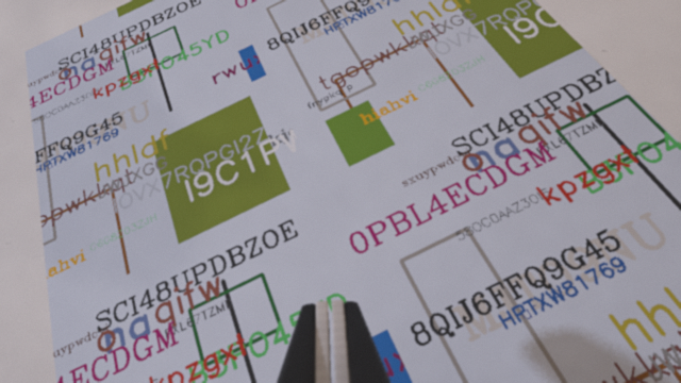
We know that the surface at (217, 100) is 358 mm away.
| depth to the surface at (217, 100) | 358 mm |
